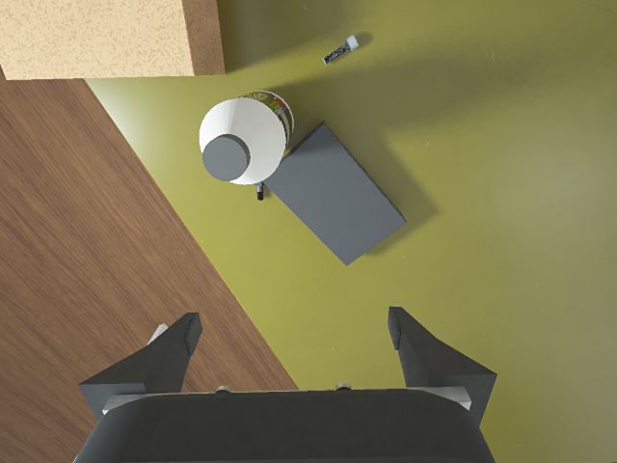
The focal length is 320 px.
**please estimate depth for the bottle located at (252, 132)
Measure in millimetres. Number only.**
236

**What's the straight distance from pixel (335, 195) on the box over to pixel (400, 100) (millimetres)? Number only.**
126

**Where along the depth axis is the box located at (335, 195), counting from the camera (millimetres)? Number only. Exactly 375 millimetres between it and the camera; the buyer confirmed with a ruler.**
375

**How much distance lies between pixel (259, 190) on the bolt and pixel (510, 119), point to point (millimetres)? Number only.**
299

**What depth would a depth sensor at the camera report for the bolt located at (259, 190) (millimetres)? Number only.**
397

